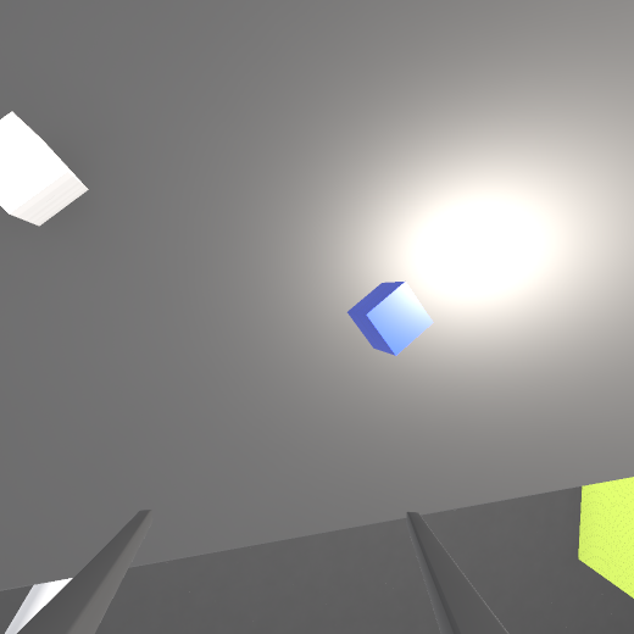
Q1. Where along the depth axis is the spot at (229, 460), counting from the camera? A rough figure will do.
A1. 20 centimeters

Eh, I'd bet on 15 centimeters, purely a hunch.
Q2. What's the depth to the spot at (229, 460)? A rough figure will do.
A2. 20 centimeters

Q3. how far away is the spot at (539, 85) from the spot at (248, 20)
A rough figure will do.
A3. 18 centimeters

